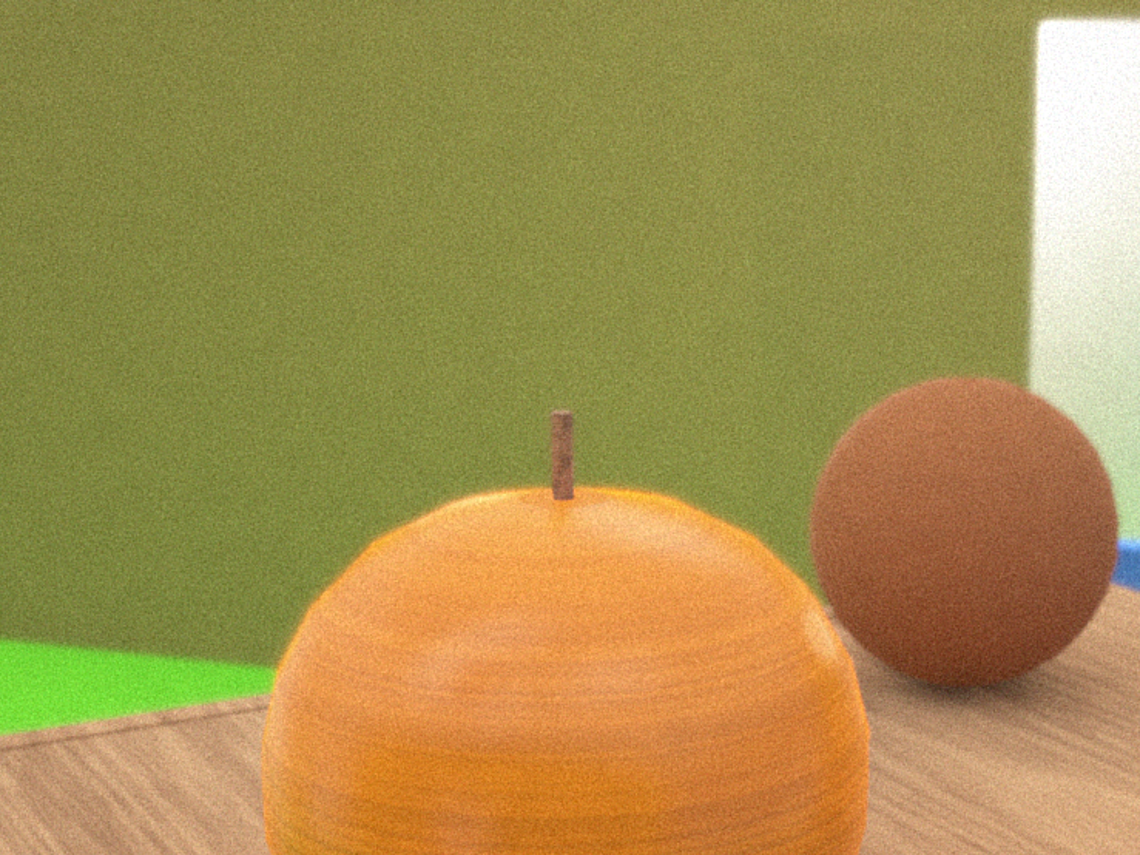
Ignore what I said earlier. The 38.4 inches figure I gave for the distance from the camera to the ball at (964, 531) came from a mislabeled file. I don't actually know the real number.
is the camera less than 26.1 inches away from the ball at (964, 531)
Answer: yes
